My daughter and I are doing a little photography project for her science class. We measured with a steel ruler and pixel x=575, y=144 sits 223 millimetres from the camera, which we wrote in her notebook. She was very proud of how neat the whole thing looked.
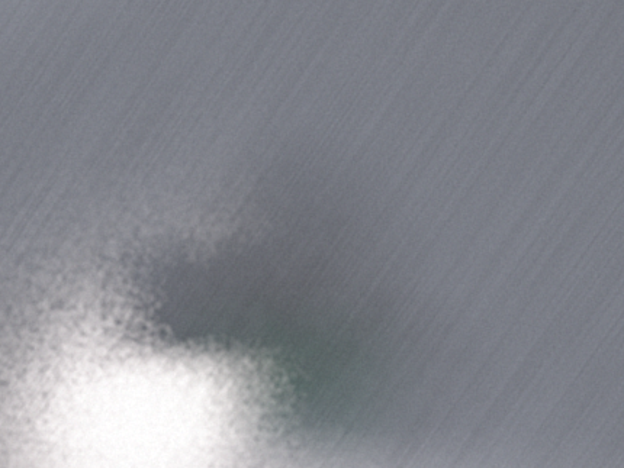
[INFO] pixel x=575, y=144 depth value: 223 millimetres
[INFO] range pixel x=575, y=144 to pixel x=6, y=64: 170 millimetres
